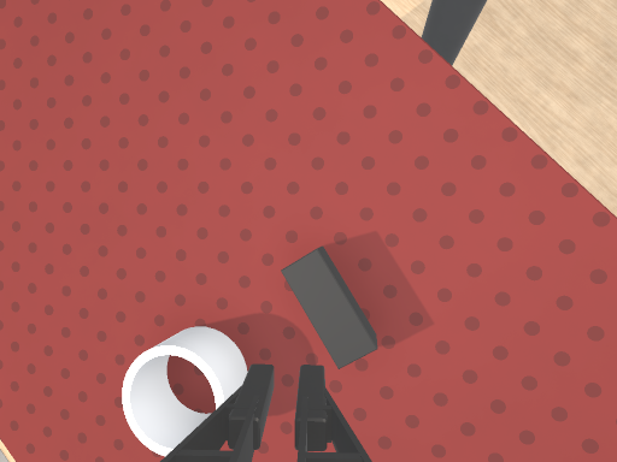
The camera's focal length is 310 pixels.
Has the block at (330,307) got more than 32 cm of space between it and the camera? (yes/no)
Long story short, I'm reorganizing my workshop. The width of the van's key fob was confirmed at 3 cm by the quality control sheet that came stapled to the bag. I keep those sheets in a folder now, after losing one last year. No
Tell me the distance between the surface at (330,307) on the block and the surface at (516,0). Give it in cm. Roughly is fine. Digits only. 125
